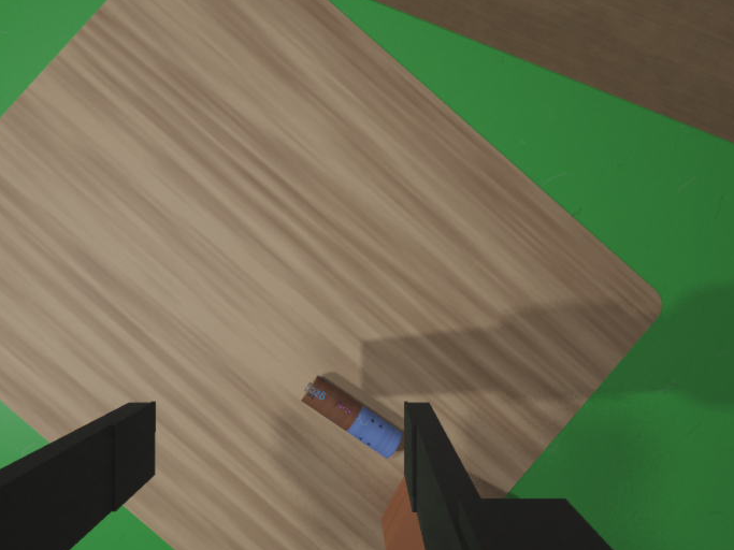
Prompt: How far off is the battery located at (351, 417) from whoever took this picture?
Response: 20.5 cm

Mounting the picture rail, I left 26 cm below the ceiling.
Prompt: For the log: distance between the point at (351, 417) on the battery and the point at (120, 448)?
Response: 10.8 cm

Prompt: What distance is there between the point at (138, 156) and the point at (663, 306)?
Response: 27.6 cm

